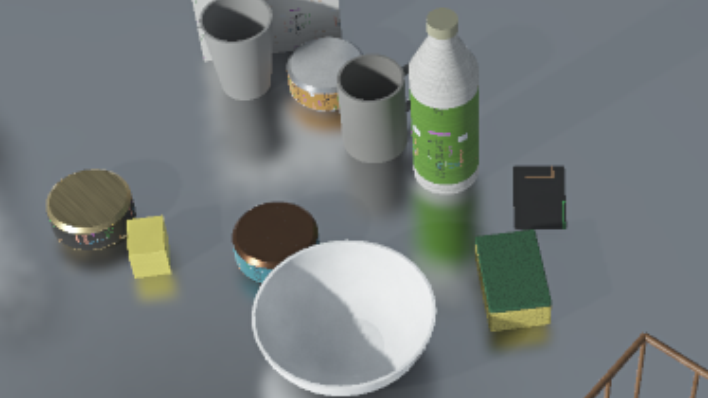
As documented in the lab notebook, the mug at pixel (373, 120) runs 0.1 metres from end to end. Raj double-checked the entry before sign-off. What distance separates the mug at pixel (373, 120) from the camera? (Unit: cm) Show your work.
Physical span ≈ 10.0 cm, as given
Edges: (371, 54), (377, 161)
Apparent span = sqrt((377 - 371)^2 + (161 - 54)^2) = 107 px
Focal length ≈ 1600 px
Distance from the camera = focal length * physical span / apparent span = 1600 * 10.0 / 107 = 149.5 cm
